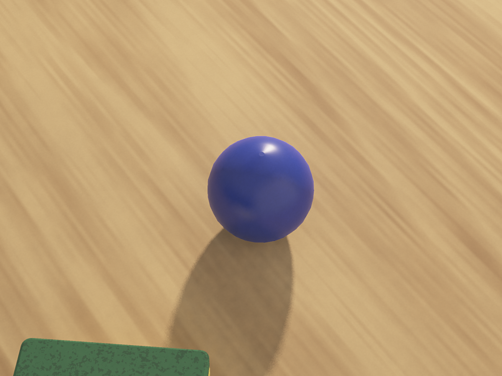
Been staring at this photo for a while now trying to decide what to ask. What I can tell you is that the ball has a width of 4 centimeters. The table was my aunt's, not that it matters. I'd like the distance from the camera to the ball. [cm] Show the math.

Physical size = 4.0 cm (from the question)
Edge pixels: (207, 189), (313, 189)
Size in pixels = 313 − 207 = 106 px
Focal length ≈ 950 px
Distance = focal length × physical size ÷ size in pixels = 950 × 4.0 ÷ 106 = 35.8 cm
